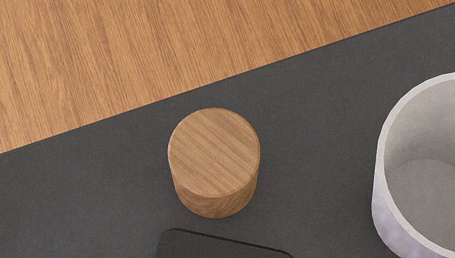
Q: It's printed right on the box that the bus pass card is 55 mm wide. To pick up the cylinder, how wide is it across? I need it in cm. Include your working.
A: Depth ≈ 40.3 cm
Endpoints: (171, 173), (260, 152)
Span in pixels = √((260 - 171)² + (173 - 152)²) = 91 px
Focal length ≈ 890 px
Physical span = depth · span in pixels / focal length = 40.3 · 91 / 890 = 4.1 cm
